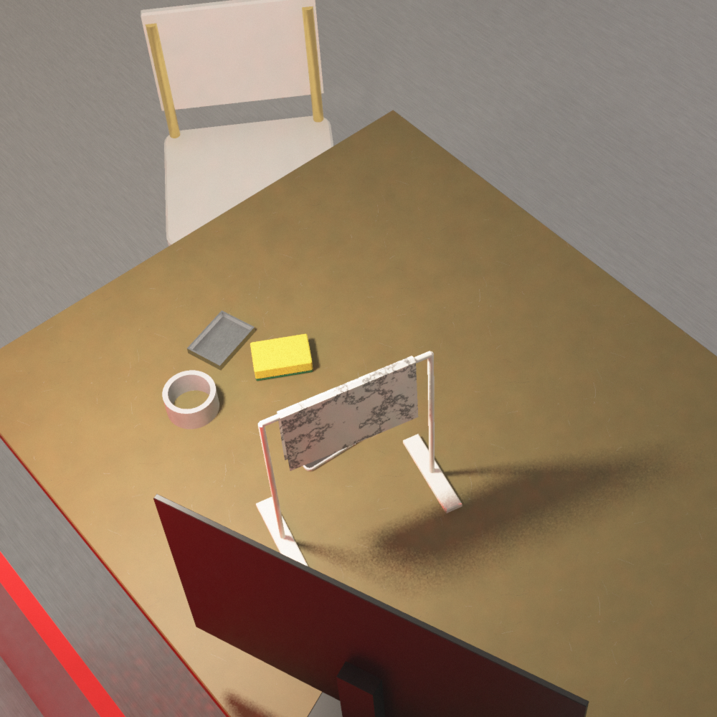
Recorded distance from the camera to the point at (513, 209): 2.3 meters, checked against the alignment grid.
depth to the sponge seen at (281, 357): 2.1 meters
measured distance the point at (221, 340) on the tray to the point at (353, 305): 0.2 meters
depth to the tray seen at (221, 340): 2.1 meters
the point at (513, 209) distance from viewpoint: 2.3 meters
